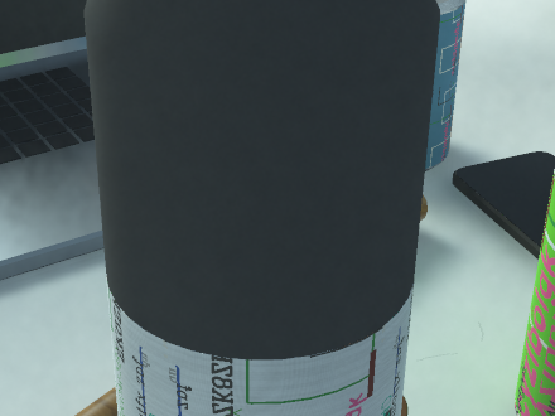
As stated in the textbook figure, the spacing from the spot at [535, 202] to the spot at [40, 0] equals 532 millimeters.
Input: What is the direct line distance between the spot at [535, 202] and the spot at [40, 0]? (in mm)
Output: I get 532 millimeters.
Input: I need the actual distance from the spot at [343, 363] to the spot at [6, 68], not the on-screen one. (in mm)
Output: Straight line: 763 millimeters.
